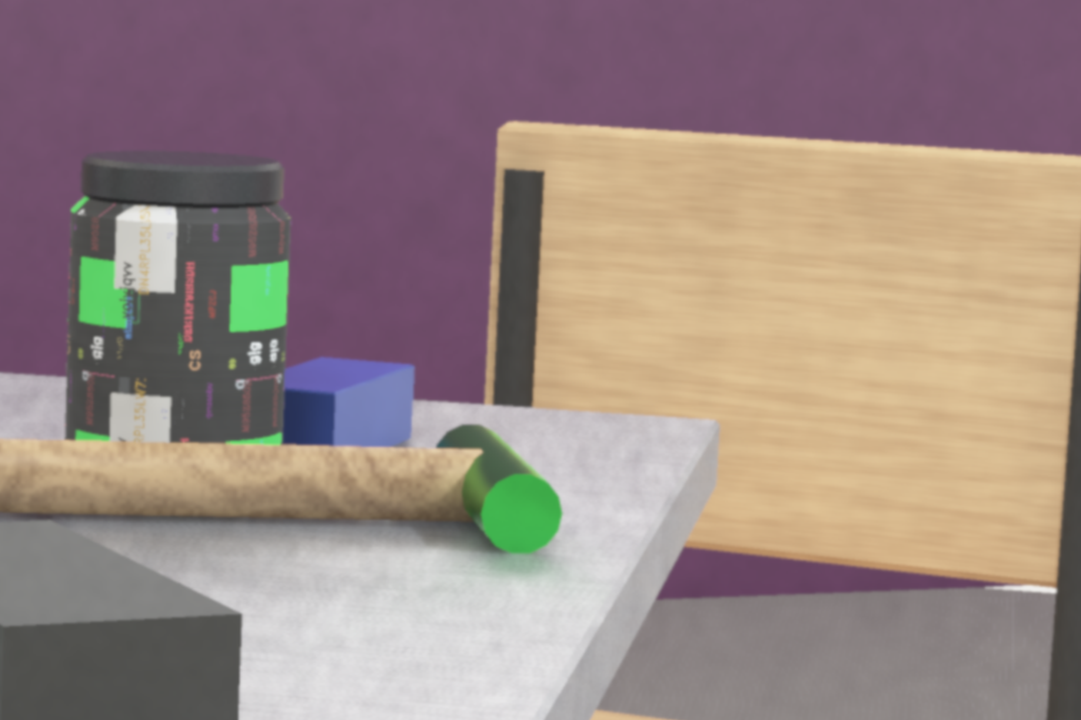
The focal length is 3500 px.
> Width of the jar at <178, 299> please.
0.08 meters.
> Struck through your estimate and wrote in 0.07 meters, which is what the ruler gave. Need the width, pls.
0.07 meters.
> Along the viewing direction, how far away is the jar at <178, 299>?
1.11 meters.
